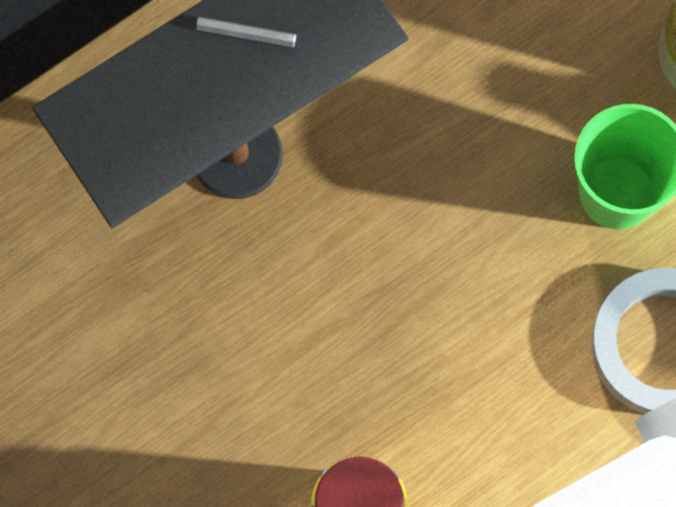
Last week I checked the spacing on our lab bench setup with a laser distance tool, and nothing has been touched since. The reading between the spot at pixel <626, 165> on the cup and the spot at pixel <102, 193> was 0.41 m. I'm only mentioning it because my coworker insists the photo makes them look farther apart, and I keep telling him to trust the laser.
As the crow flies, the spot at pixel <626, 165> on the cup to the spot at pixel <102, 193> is 0.41 m.
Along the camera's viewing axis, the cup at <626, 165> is 1.61 m out.
